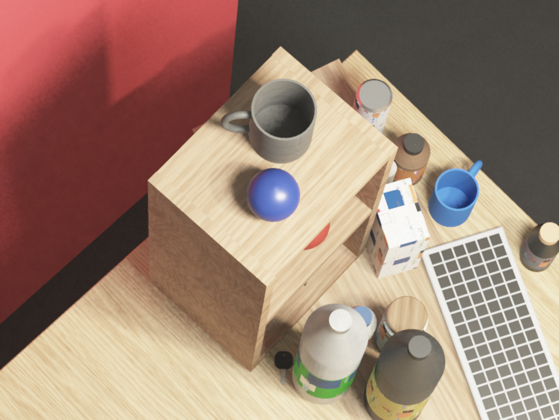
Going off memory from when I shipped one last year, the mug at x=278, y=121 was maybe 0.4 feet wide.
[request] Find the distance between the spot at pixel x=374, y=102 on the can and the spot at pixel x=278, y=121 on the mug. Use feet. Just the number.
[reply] 1.3
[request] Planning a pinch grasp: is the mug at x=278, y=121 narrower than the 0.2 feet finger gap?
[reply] No.
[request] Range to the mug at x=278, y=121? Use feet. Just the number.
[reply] 8.4
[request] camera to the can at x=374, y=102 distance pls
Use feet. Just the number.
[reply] 9.6
